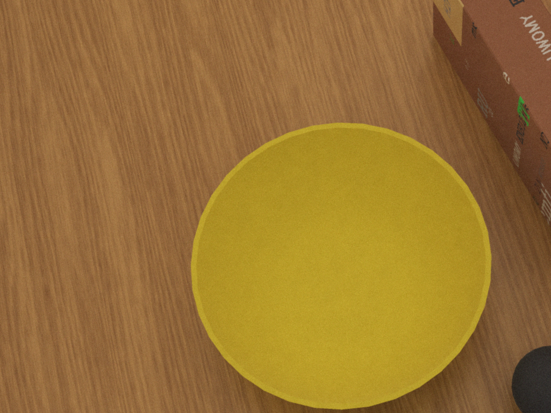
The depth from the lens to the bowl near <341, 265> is 80 cm.
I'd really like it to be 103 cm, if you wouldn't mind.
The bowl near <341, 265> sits 80 cm from the camera.
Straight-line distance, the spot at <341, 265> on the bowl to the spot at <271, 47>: 15 cm.
